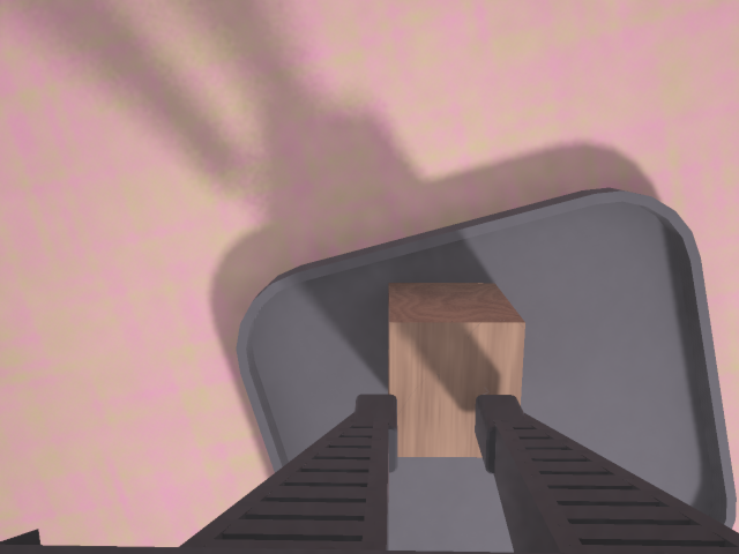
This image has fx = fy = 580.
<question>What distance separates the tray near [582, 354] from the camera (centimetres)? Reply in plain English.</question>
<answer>Maybe 17.6 centimetres.</answer>
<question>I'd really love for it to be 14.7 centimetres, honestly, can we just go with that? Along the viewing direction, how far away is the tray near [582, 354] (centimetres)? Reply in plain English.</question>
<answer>About 17.6 centimetres from the camera.</answer>
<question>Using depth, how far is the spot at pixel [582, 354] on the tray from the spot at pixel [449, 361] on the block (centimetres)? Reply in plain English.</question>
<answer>Approximately 6 centimetres.</answer>
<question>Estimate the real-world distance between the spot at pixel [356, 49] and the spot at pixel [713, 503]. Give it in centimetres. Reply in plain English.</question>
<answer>About 17.8 centimetres apart.</answer>
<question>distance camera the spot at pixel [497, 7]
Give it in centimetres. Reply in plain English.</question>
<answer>Around 15.7 centimetres.</answer>
